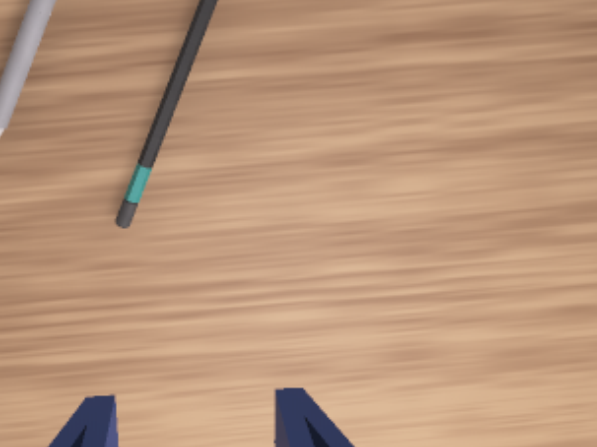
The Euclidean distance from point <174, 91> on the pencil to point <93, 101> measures 3.9 centimeters.
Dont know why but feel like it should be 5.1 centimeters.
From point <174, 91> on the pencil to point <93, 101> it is 3.9 centimeters.
